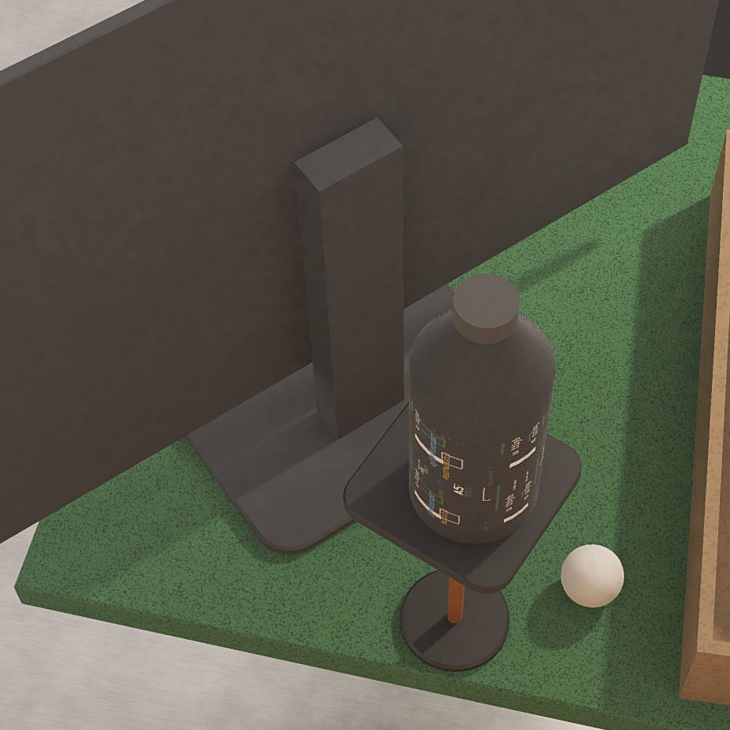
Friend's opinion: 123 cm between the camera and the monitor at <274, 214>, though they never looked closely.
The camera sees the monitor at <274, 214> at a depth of 92 cm.
